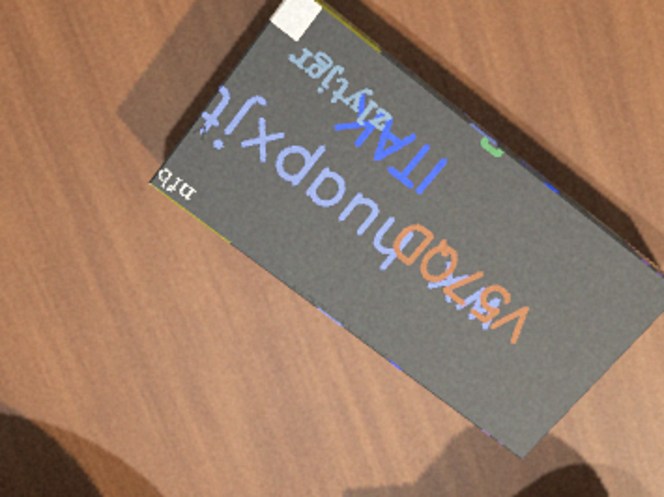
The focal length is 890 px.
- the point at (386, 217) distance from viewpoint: 0.28 m.
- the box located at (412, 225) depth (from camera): 0.28 m.
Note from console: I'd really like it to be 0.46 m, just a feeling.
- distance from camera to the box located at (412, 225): 0.28 m.
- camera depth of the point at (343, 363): 0.32 m.
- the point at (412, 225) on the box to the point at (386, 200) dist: 0.01 m.
